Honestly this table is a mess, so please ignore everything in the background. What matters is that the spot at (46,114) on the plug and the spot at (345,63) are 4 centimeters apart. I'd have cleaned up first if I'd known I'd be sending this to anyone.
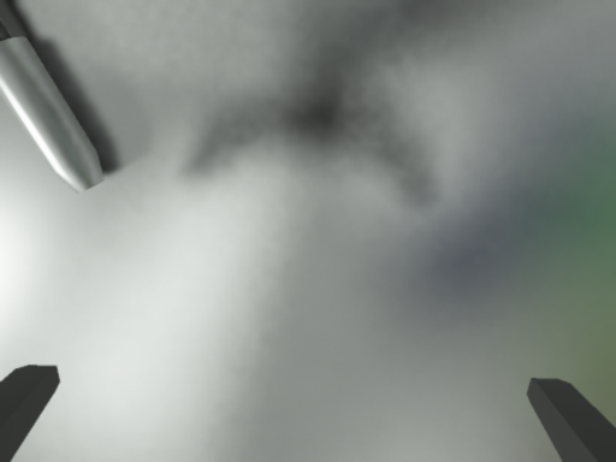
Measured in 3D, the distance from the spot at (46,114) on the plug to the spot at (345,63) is 4 centimeters.
